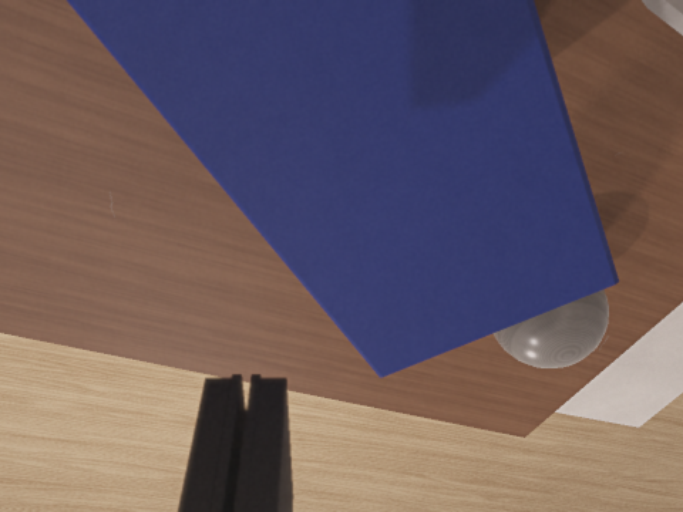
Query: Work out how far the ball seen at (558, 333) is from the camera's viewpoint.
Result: It's 22.8cm away.
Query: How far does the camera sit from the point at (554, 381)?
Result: About 32.1cm from the camera.
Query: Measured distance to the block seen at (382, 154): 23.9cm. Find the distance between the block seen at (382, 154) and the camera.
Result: The depth is 23.9cm.
